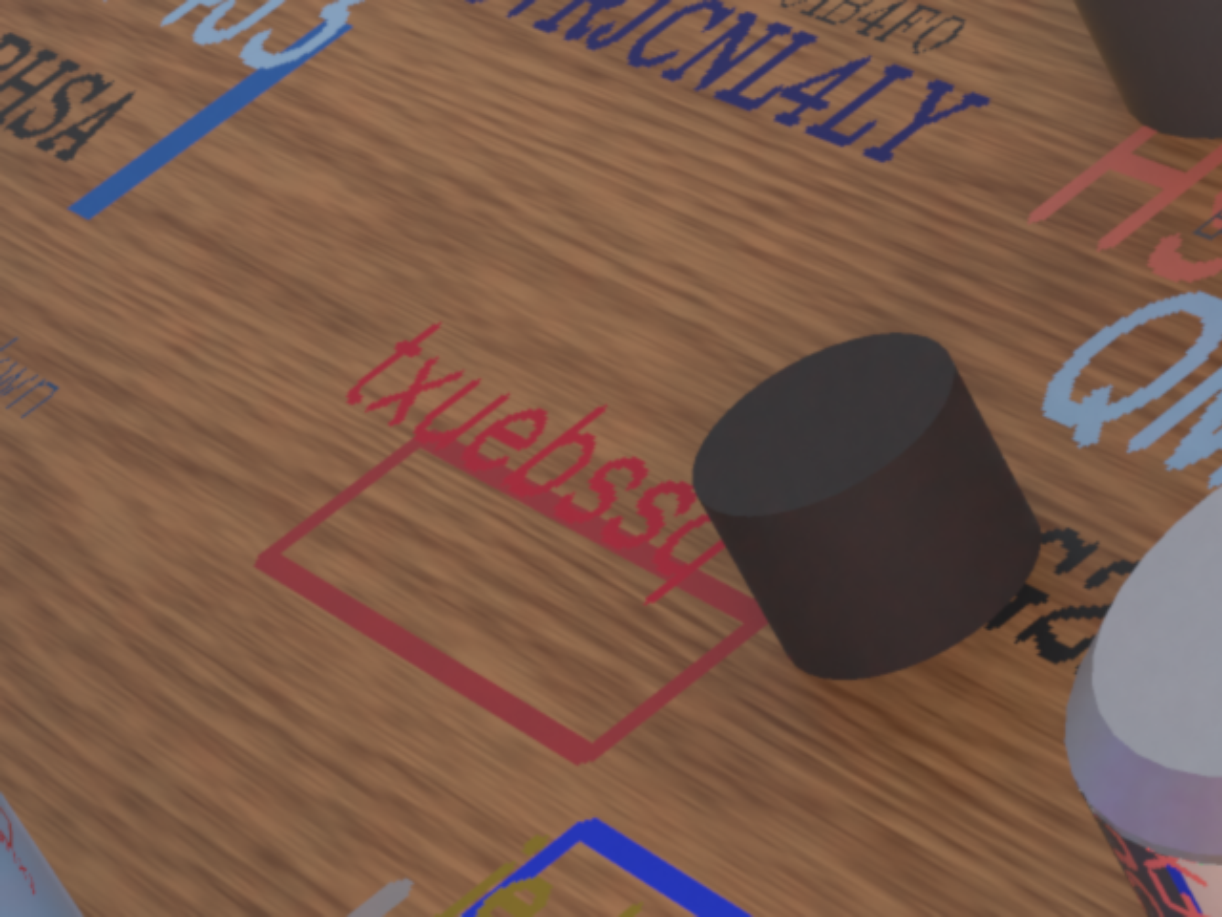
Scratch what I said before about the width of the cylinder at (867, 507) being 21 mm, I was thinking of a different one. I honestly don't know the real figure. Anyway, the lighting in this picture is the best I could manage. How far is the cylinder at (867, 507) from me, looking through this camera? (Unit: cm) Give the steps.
Real size: about 3.5 cm
Edge pixels: (743, 576), (992, 438)
Size in pixels = sqrt((992 - 743)^2 + (576 - 438)^2) = 285 px
Focal length: about 5680 px
Distance = focal length * real size / size in pixels = 5680 * 3.5 / 285 = 69.8 cm
